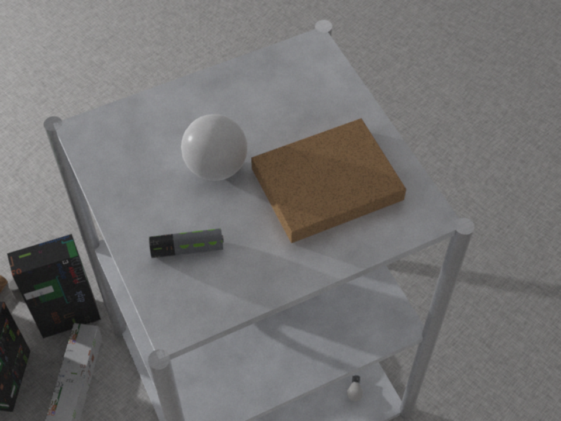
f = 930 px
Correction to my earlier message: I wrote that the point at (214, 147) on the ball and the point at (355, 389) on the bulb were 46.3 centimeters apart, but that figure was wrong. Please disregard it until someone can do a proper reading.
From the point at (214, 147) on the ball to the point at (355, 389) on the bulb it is 56.4 centimeters.
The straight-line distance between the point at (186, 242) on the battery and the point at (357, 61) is 91.7 centimeters.
